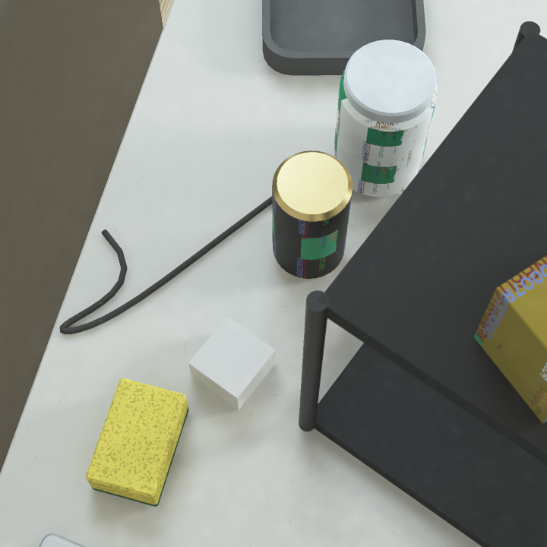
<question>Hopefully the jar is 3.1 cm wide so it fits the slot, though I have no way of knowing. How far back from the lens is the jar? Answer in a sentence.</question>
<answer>In camera coordinates, the jar has a depth of 88.7 cm.</answer>
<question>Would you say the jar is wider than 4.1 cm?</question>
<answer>yes</answer>
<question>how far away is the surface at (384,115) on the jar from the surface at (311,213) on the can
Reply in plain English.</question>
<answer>Straight-line distance, the surface at (311,213) on the can to the surface at (384,115) on the jar: 10.4 cm.</answer>
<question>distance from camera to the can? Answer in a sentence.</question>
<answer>The can sits 86.7 cm from the camera.</answer>
